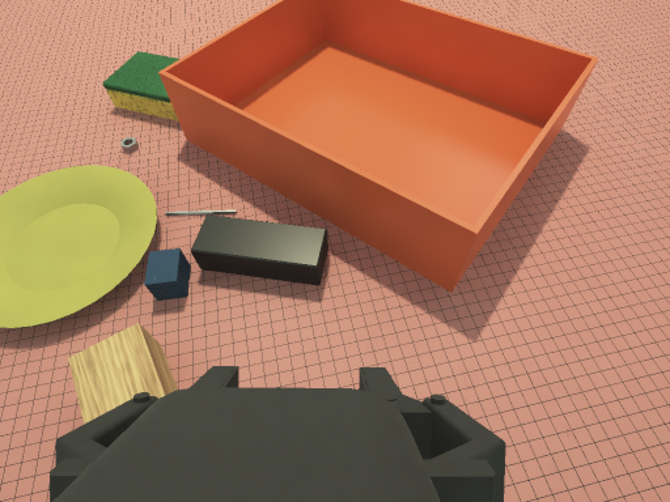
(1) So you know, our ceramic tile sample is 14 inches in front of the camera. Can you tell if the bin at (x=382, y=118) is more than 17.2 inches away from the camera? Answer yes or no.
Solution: no
